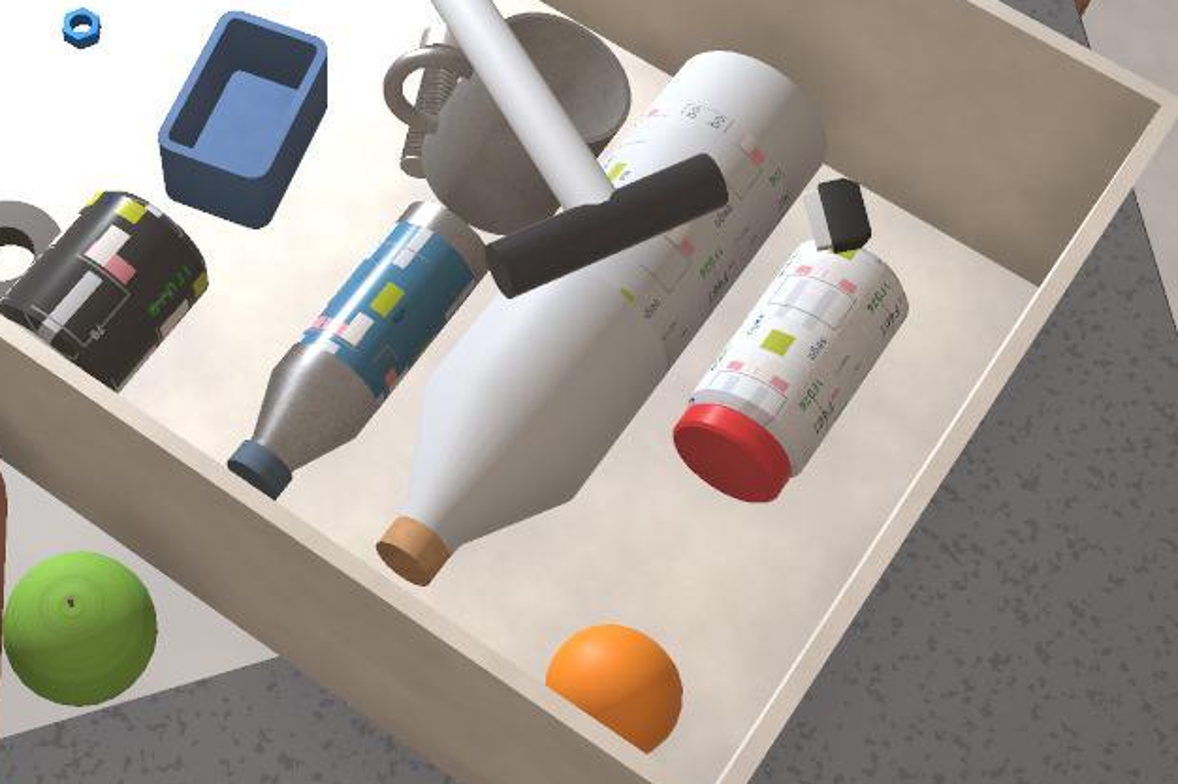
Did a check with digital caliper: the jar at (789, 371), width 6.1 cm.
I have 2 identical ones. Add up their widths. 12.2 cm.
